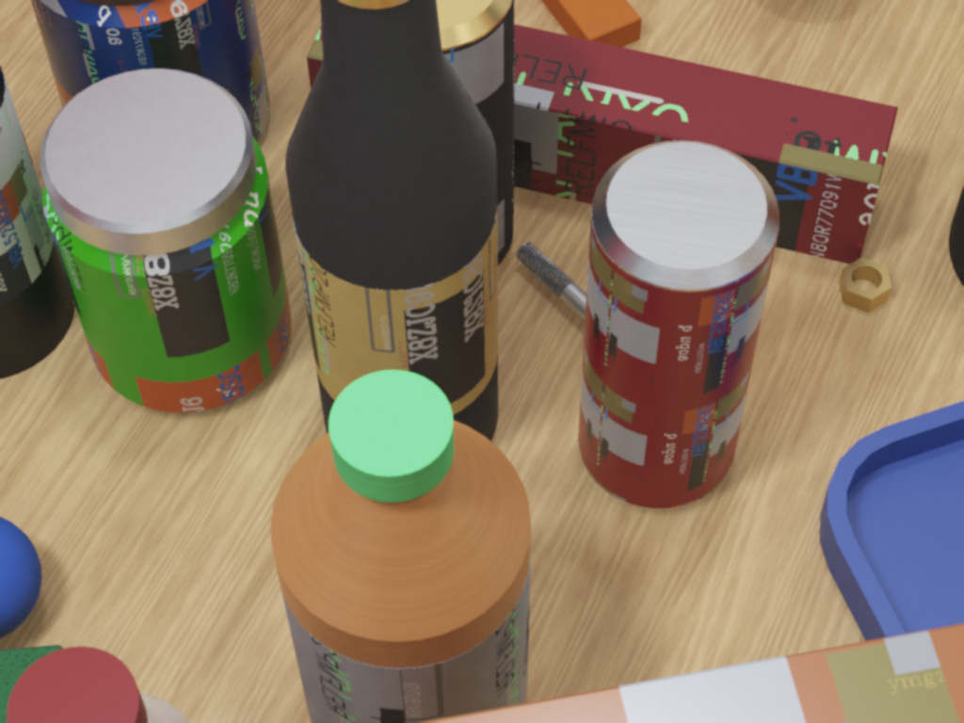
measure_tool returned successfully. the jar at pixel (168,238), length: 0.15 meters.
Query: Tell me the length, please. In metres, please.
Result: It's 0.15 metres long.
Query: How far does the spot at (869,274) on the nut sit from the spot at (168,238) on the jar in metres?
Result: It comes to 0.324 metres.
